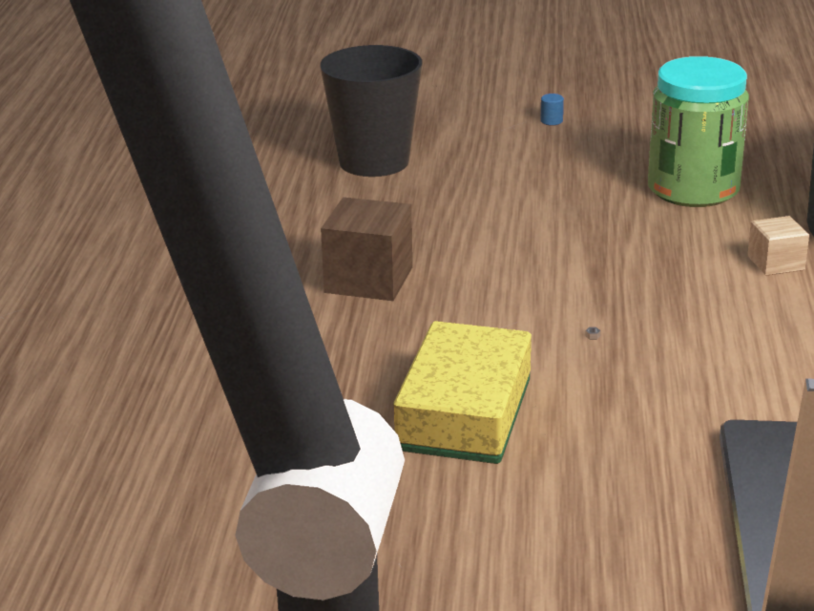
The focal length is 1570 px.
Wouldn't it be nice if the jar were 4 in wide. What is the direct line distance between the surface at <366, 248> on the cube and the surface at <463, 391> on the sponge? About 8.1 in
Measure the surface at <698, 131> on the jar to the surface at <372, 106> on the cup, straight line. About 10.9 in
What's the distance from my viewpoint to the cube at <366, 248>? About 46.9 in
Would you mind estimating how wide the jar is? About 3 in
